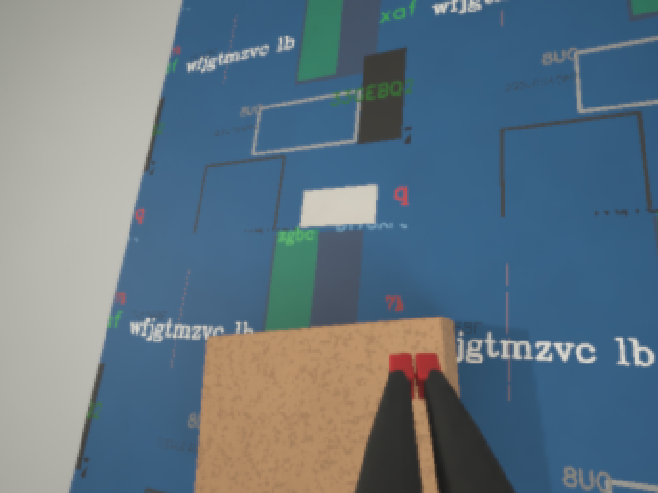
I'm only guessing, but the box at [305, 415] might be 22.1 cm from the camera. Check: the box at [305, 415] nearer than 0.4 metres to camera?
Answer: yes
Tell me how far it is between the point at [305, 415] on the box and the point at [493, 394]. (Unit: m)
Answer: 0.109 metres or so.
